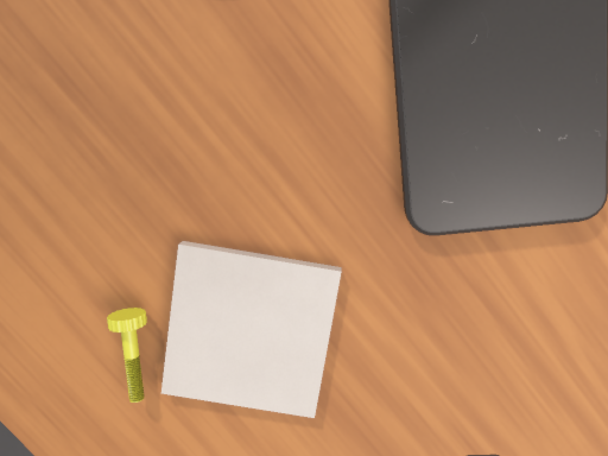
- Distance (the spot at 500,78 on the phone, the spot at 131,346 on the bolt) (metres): 0.173
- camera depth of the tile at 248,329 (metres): 0.199
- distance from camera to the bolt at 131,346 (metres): 0.199
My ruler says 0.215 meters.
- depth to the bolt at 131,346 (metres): 0.215
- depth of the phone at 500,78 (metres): 0.186
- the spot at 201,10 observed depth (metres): 0.196
